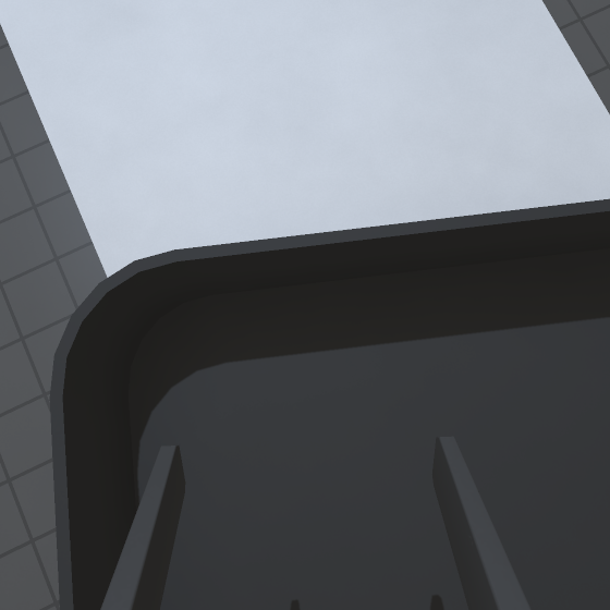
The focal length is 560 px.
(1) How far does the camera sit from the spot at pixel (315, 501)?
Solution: approximately 223 millimetres
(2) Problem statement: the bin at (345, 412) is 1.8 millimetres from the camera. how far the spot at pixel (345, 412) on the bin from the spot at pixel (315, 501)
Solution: approximately 37 millimetres
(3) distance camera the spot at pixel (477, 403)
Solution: approximately 228 millimetres
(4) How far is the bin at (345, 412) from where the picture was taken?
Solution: Roughly 228 millimetres. The 1.8 millimetres figure must have the wrong number or unit.
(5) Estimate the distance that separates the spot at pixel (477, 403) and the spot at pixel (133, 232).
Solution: approximately 161 millimetres
